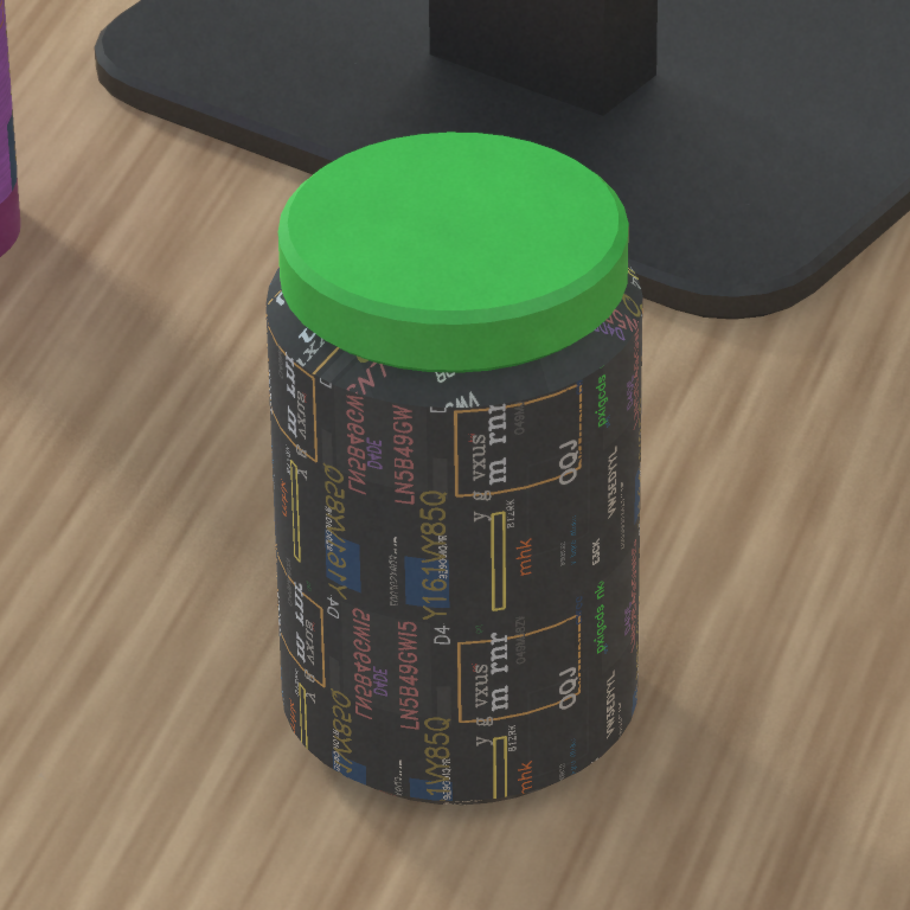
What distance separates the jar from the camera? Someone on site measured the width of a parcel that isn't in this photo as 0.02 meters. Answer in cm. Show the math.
Actual size ≈ 7.7 cm
Edge pixels: (273, 468), (640, 468)
Size in the image = 640 − 273 = 367 px
Focal length ≈ 4880 px
Distance = focal length × actual size ÷ size in the image = 4880 × 7.7 ÷ 367 = 102.4 cm
